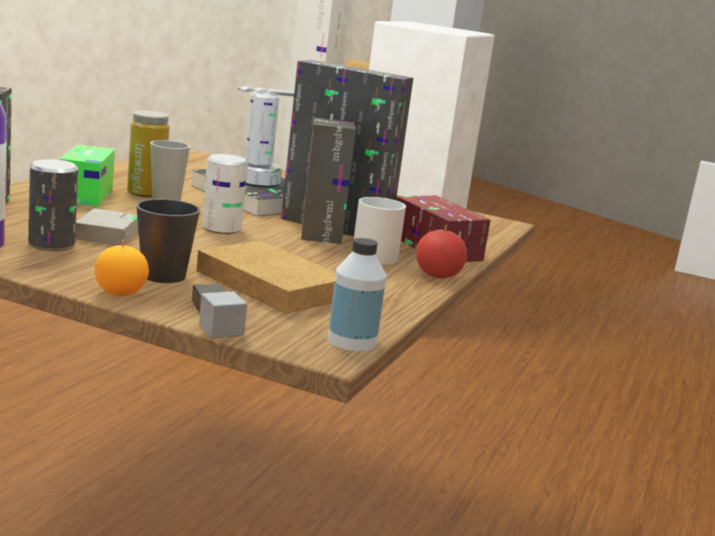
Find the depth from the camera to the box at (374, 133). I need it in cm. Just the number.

159.3

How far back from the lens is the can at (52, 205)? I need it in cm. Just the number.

134.9

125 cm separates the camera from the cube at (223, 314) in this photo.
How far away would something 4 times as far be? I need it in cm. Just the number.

500

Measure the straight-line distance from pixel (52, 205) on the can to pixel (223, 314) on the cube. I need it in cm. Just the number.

41.2

